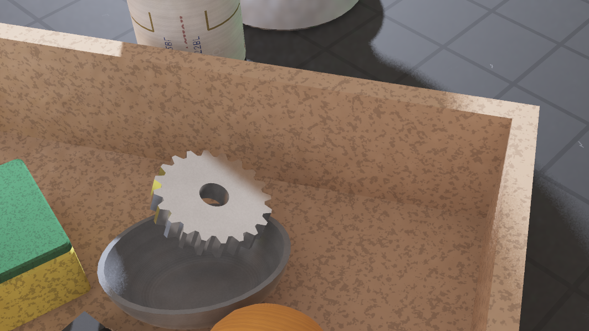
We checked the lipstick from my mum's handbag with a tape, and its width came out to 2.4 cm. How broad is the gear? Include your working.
Depth ≈ 34.4 cm
Edges: (154, 180), (265, 226)
Span in the image = sqrt((265 - 154)^2 + (226 - 180)^2) = 120 px
Focal length ≈ 720 px
True span = depth * span in the image / focal length = 34.4 * 120 / 720 = 5.7 cm
